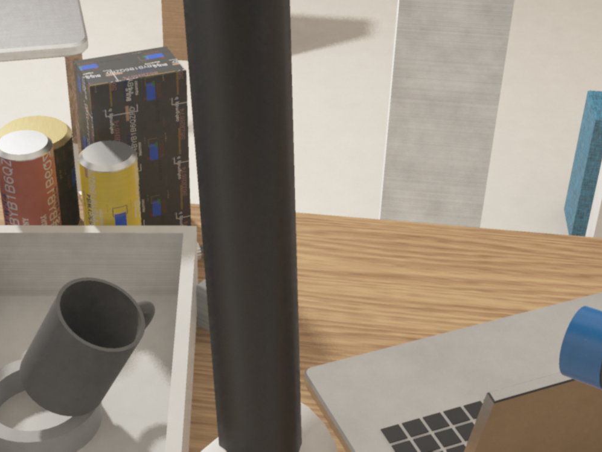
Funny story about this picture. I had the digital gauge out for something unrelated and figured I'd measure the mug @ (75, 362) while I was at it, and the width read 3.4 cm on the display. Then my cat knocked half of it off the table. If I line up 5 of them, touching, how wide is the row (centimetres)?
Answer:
17 cm
